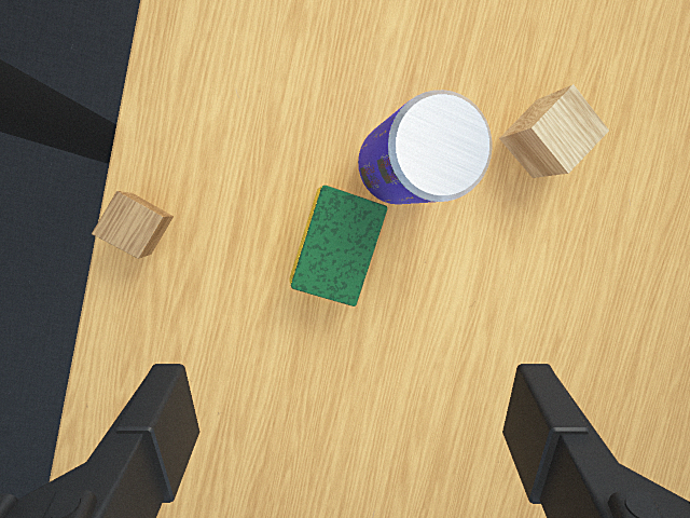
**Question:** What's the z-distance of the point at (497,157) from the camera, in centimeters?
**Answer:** 41.1 cm

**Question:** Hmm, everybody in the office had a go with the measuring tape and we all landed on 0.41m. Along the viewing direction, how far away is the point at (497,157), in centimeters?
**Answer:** 41 cm

